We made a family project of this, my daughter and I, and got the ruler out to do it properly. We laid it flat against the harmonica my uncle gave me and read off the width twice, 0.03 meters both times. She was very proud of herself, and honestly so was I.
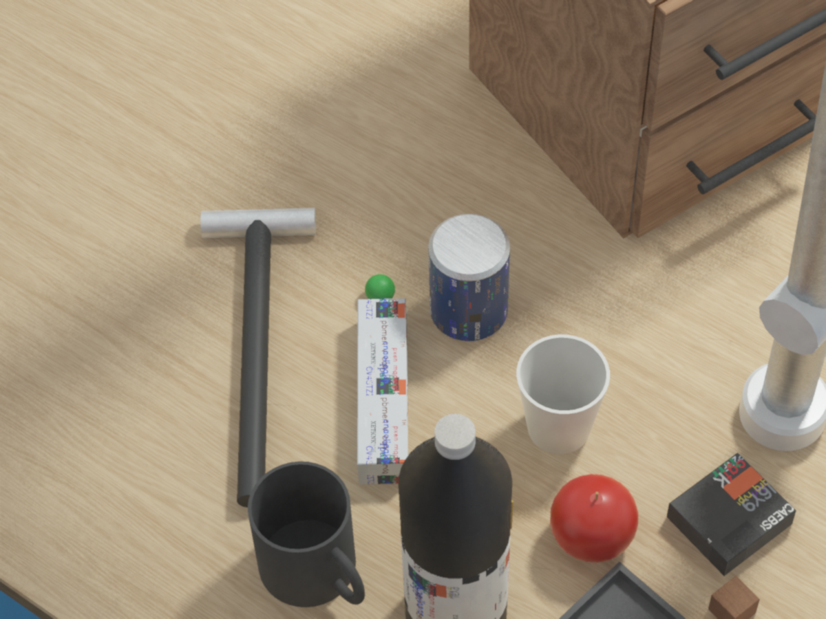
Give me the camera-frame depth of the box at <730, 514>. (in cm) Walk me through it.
True span ≈ 8.7 cm
Opposite edges: (692, 543), (769, 484)
Apparent span = √((769 − 692)² + (543 − 484)²) = 97 px
Focal length ≈ 2020 px
Distance = focal length × true span / apparent span = 2020 × 8.7 / 97 = 181.2 cm
